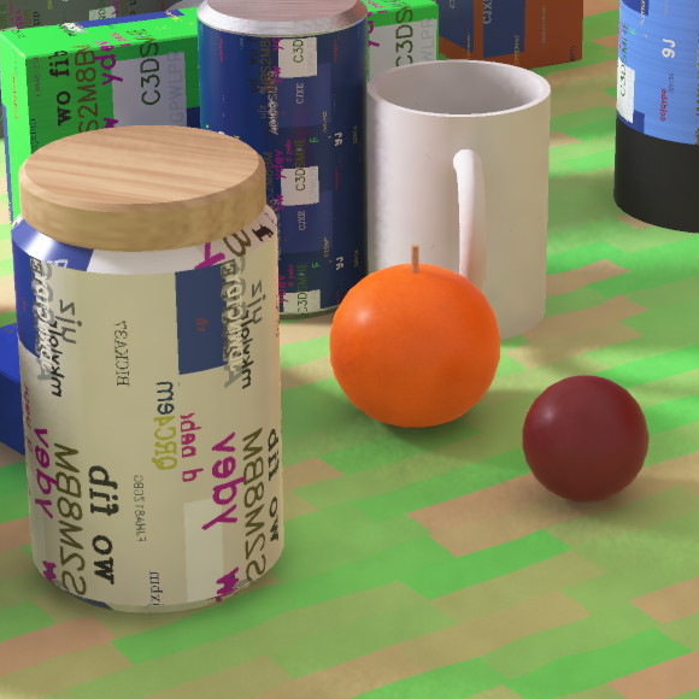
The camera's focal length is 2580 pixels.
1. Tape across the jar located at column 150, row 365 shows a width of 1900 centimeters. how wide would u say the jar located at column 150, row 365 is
About 7.9 centimeters, going by the photo. Is 1900 centimeters a typo?
